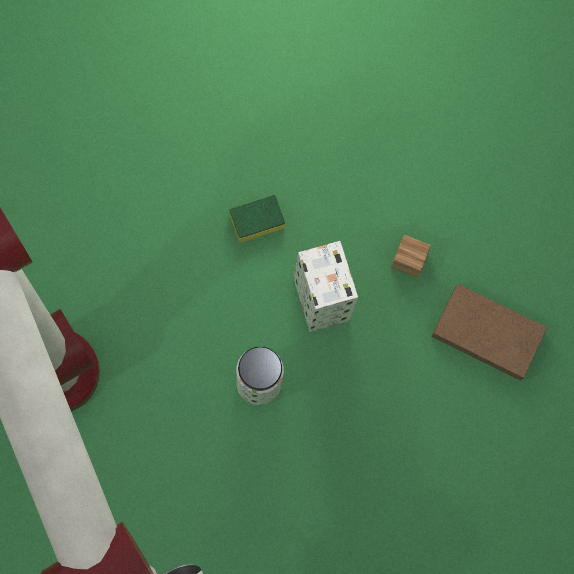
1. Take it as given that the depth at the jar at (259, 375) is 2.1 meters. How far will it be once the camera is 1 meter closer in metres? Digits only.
1.1
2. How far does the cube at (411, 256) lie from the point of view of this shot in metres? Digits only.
2.26
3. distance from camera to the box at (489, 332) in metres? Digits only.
2.26
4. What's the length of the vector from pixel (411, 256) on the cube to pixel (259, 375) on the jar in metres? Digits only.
0.36
